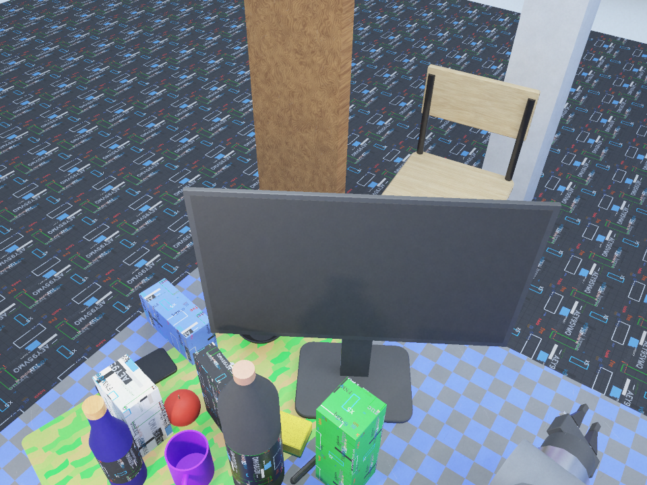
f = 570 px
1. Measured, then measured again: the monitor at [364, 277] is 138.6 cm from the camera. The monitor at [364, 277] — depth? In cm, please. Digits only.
138.6
